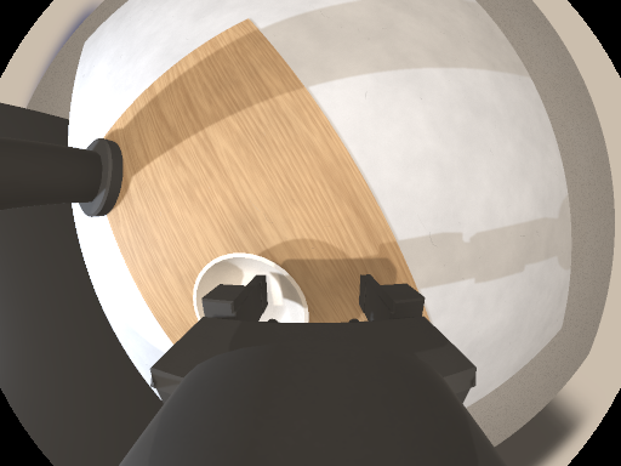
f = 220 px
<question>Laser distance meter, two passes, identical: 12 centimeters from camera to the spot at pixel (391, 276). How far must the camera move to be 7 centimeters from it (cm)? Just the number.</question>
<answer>5</answer>
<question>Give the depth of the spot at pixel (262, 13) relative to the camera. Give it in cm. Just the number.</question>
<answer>10.1</answer>
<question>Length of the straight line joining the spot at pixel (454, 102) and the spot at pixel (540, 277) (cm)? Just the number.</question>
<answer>17.7</answer>
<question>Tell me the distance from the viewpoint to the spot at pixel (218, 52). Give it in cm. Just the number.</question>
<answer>10.6</answer>
